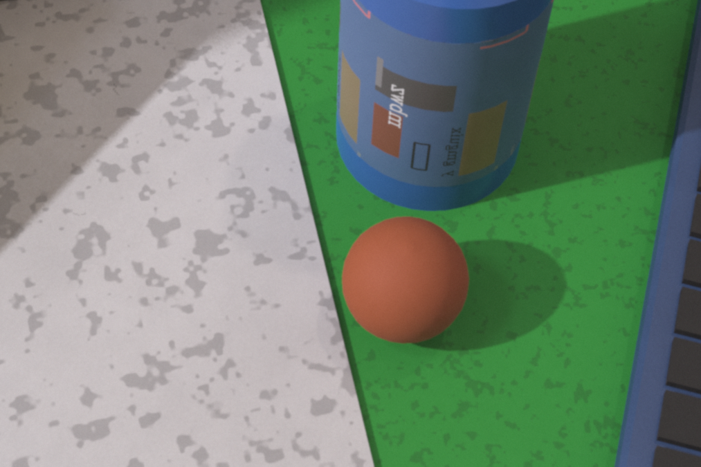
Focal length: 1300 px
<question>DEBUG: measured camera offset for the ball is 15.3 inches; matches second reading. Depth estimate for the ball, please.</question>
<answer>15.3 inches.</answer>
